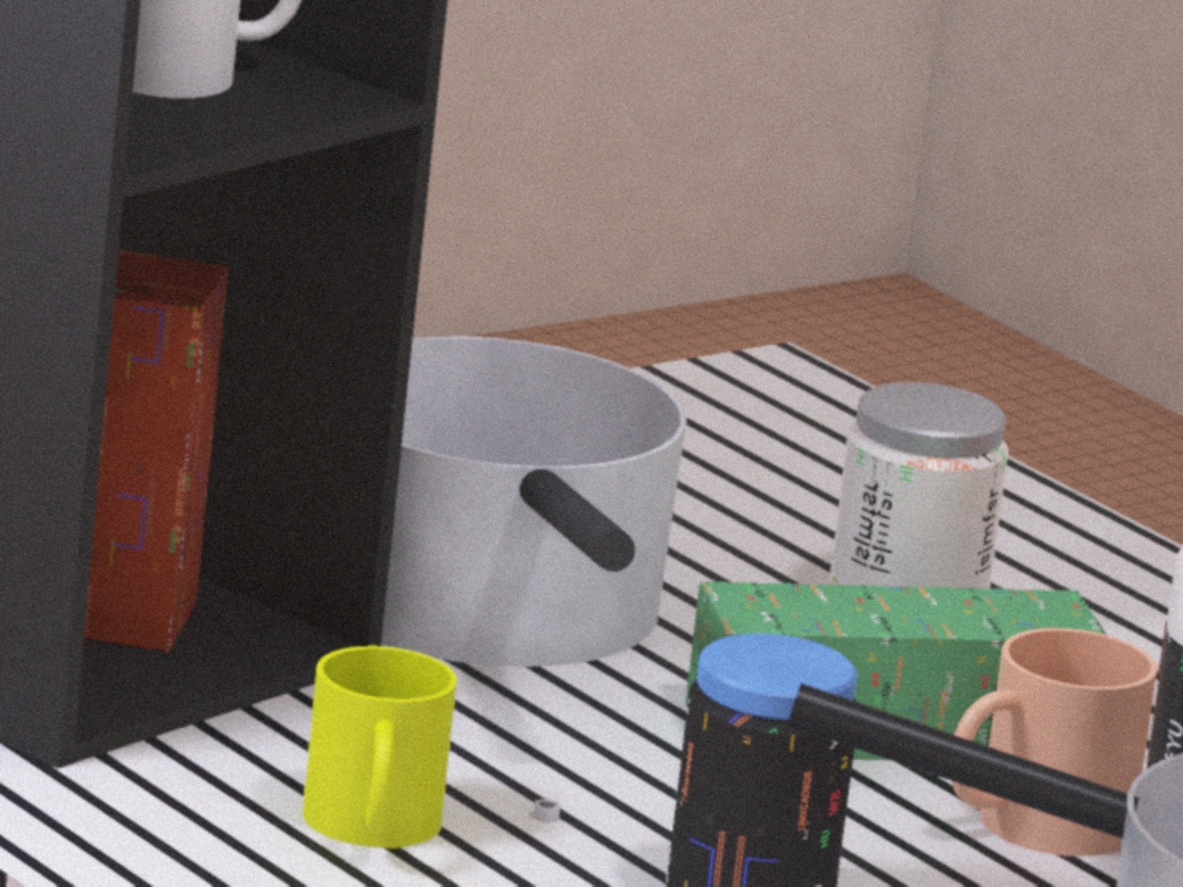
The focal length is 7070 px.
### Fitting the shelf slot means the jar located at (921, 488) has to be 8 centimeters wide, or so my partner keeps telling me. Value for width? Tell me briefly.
roughly 9 centimeters

